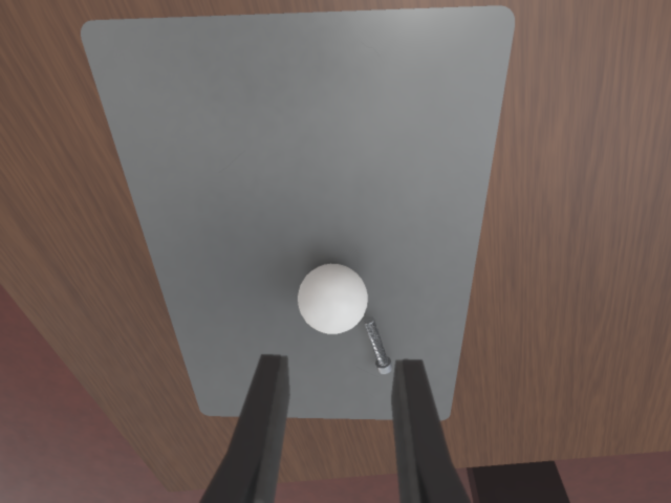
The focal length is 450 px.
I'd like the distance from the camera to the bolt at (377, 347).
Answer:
41.6 centimetres
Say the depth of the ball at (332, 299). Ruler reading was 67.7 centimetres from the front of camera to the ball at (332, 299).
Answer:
67.7 centimetres
